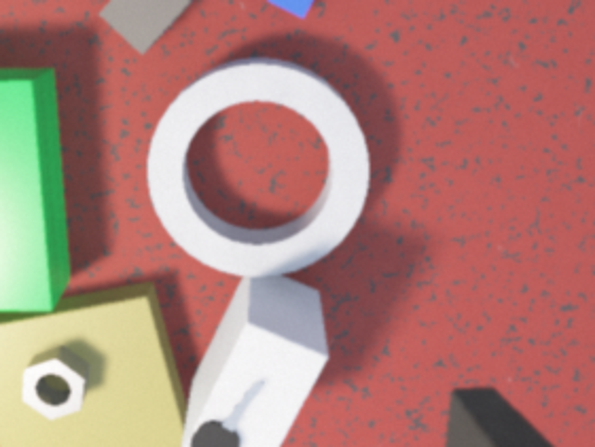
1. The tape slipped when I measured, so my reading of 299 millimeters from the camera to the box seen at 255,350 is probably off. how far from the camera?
roughly 380 millimeters
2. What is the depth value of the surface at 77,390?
roughly 426 millimeters
